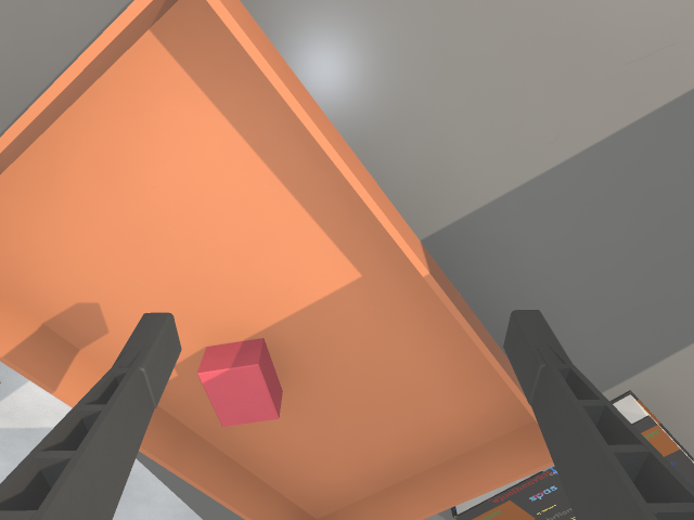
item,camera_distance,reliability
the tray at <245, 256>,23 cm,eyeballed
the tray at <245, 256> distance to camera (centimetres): 20
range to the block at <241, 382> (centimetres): 21
